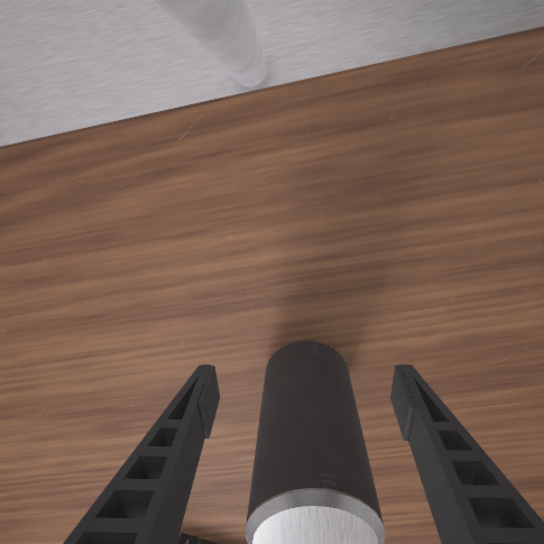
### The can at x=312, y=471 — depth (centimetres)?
15.1 centimetres.

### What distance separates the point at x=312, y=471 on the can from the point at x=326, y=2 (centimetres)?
90.2 centimetres.

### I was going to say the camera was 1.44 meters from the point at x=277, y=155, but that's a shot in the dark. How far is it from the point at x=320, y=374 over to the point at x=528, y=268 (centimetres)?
16.1 centimetres.

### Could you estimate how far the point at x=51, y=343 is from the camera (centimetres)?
27 centimetres.

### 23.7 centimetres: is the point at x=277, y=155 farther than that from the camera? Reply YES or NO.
NO.

